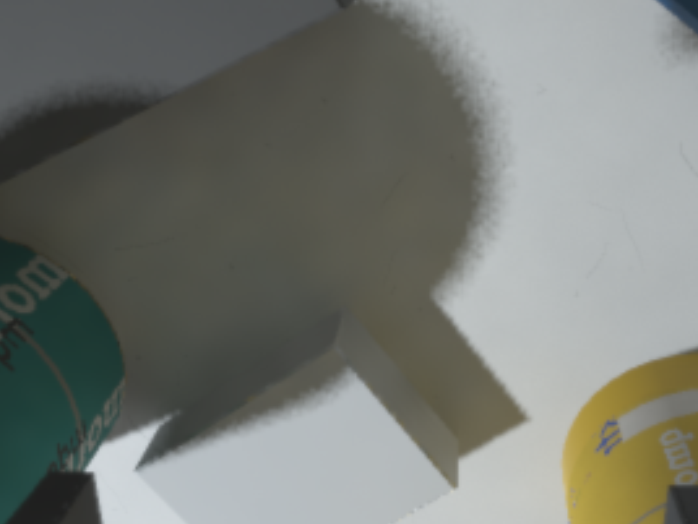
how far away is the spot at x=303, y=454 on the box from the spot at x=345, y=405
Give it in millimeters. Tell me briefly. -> approx 18 millimeters
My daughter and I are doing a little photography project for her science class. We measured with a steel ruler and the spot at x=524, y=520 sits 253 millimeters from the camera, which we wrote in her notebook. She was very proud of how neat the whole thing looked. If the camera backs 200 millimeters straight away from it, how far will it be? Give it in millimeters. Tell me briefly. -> It works out to 453 millimeters.
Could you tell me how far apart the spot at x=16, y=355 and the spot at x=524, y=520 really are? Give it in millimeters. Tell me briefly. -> Straight line: 147 millimeters.
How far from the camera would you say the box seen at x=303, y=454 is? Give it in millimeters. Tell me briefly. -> That's 226 millimeters.
